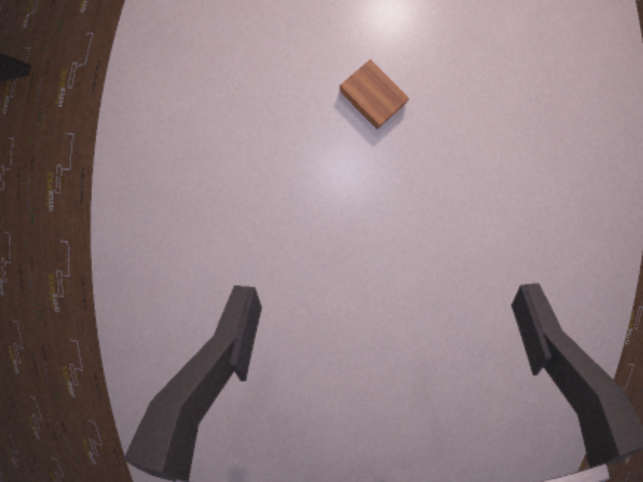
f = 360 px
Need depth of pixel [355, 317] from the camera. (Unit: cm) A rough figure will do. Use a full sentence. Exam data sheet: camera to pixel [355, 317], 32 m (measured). About 32 cm, going by the photo. Is 32 m a typo?
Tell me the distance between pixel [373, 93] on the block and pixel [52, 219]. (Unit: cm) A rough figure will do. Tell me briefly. Looks like 119 cm.
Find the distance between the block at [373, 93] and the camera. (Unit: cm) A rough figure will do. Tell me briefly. The block at [373, 93] sits about 28 cm away.
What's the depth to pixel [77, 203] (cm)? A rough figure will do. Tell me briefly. The depth is 97 cm.
